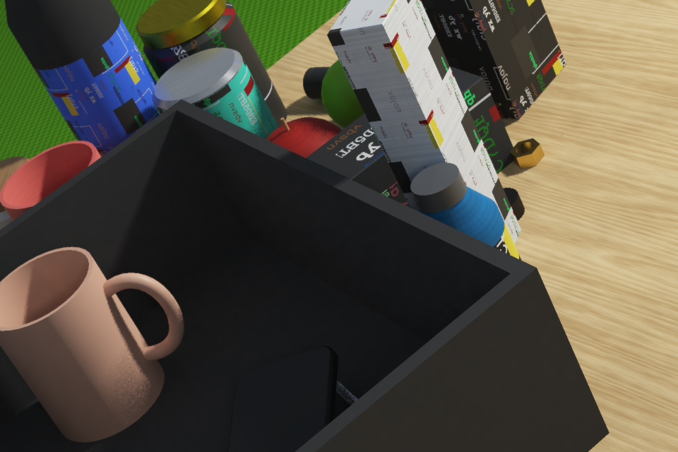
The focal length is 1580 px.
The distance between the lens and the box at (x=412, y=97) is 0.93 m.
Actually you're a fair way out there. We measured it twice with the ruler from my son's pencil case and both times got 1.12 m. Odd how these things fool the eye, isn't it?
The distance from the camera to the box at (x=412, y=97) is 1.12 m.
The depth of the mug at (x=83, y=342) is 1.21 m.
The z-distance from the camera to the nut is 1.31 m.
